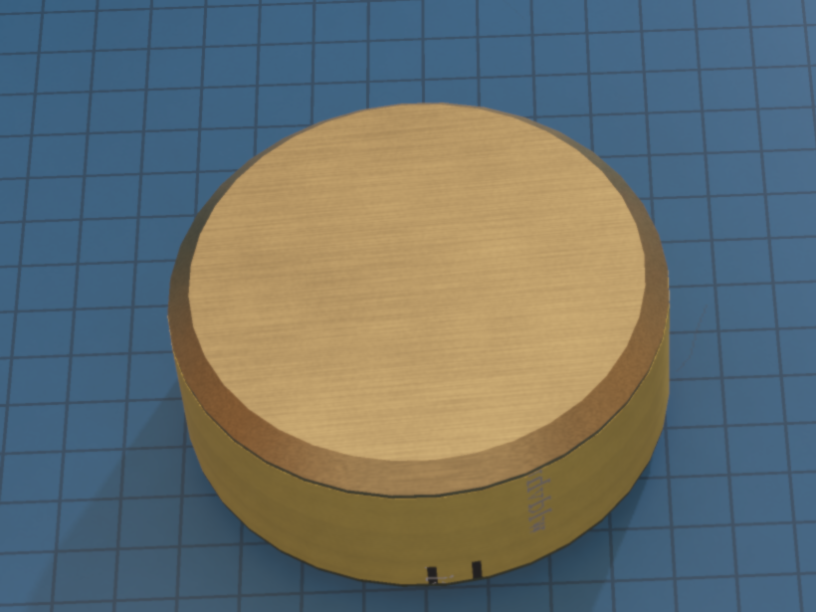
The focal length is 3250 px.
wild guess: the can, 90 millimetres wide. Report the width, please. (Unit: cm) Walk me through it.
Distance ≈ 54.4 cm
Opposite edges: (173, 352), (669, 336)
Size in pixels = sqrt((669 - 173)^2 + (352 - 336)^2) = 496 px
Real size = distance * size in pixels / focal length = 54.4 * 496 / 3250 = 8.3 cm
